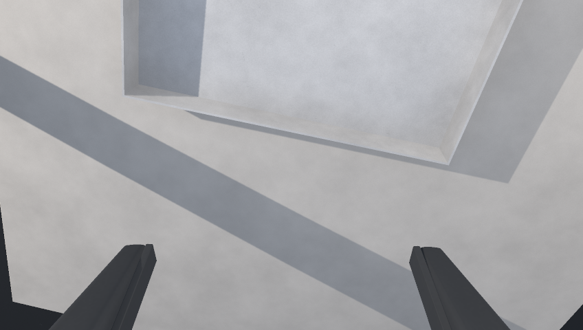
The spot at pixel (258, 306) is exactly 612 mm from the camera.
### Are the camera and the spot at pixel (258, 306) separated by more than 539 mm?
Yep

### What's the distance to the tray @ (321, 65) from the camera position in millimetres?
Approximately 422 mm

